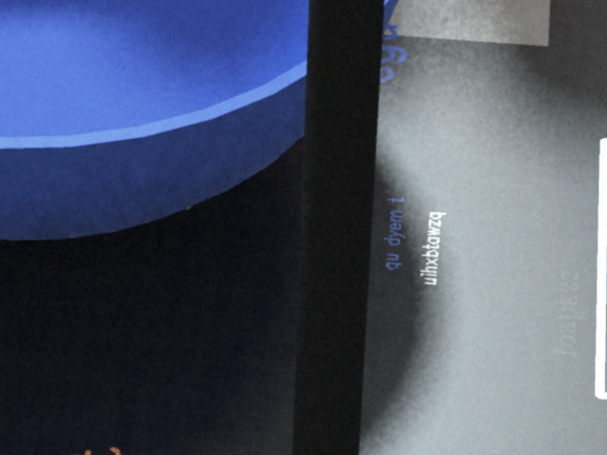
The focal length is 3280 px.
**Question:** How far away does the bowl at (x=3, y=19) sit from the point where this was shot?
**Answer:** 683 mm.

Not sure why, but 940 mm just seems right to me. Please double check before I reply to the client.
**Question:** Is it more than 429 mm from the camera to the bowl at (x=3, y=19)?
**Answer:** Yep.

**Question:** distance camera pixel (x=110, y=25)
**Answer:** 683 mm.

